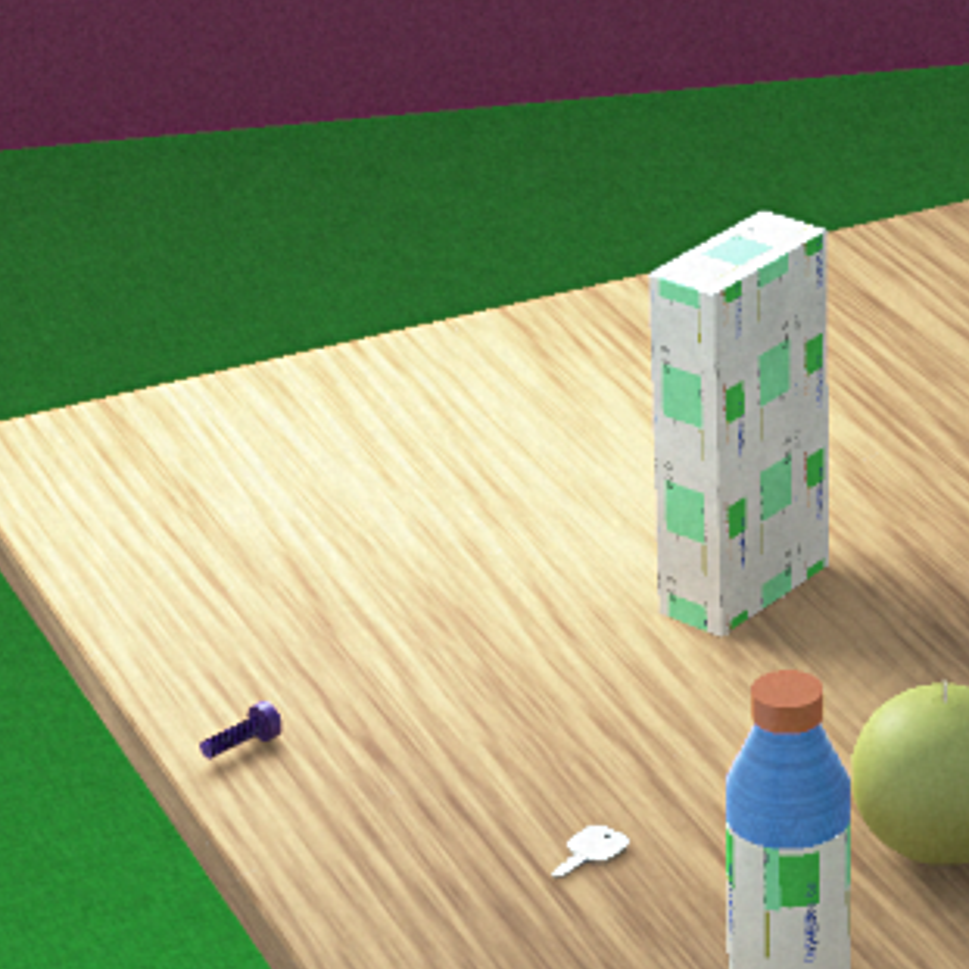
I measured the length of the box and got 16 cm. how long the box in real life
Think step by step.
Real size ≈ 16.0 cm (as stated)
Answer: 16.0 cm
